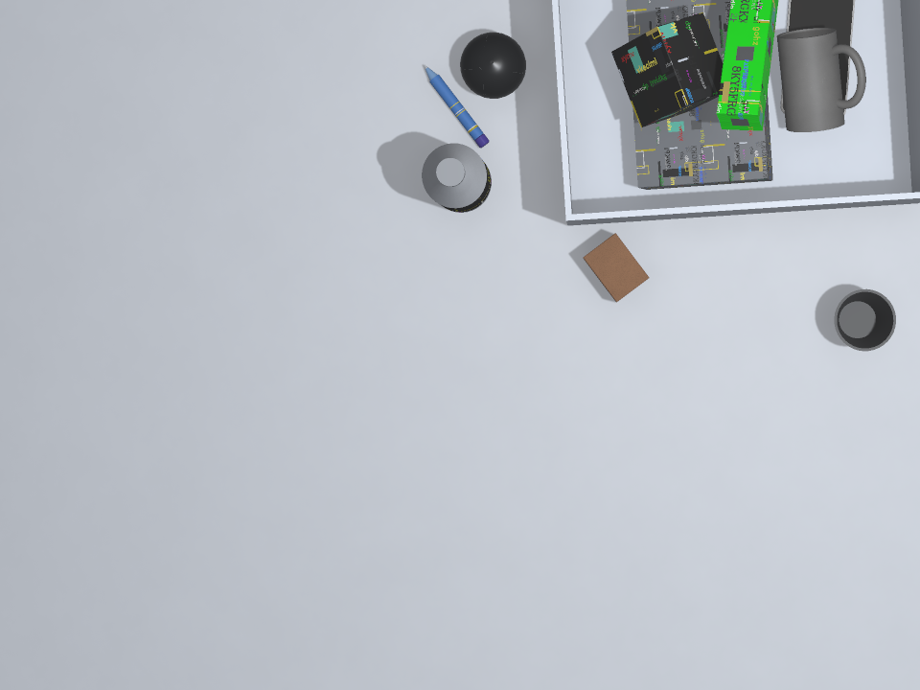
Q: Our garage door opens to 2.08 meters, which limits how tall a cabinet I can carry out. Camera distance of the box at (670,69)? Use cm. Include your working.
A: Physical size ~ 11.1 cm
Edges: (625, 87), (717, 51)
Size in pixels = sqrt((717 - 625)**2 + (87 - 51)**2) = 99 px
Focal length ~ 2560 px
Distance = focal length * physical size / size in pixels = 2560 * 11.1 / 99 = 287.0 cm
